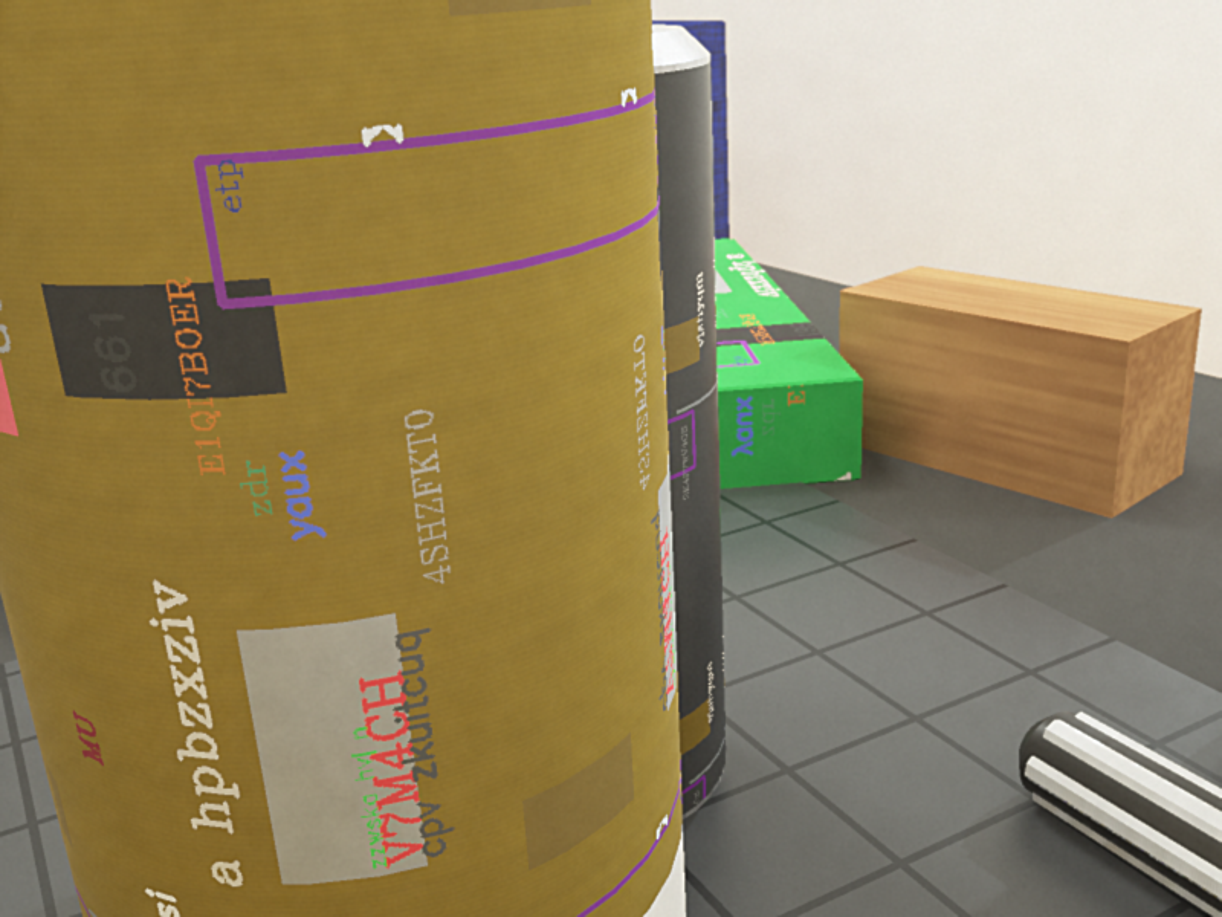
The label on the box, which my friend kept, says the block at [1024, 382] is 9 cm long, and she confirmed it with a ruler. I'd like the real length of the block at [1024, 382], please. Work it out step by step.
Actual size ~ 9.0 cm (given)
Answer: 9.0 cm
